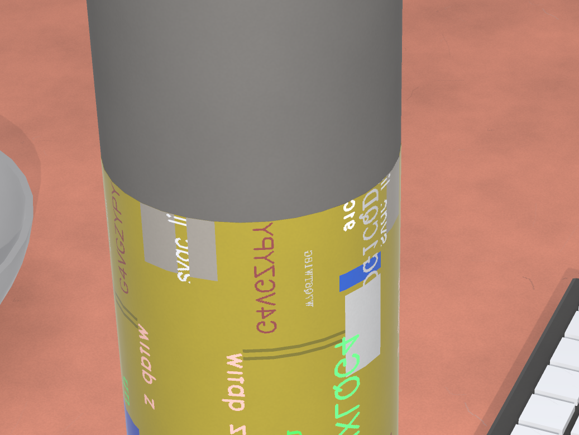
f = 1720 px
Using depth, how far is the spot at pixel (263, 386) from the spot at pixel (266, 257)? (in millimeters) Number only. 44
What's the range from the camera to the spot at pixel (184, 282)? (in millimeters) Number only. 483
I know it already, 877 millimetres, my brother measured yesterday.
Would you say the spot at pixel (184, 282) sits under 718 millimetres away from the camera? no
